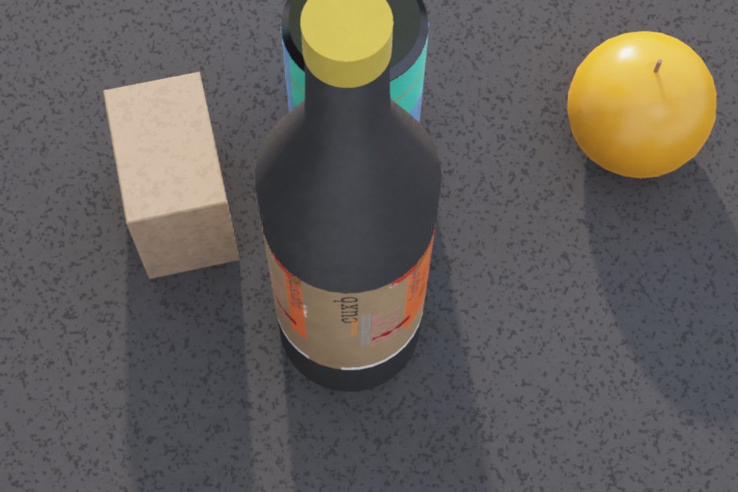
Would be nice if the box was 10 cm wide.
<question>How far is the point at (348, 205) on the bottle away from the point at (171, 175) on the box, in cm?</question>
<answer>Approximately 18 cm.</answer>
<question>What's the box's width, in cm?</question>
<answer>Approximately 5 cm.</answer>
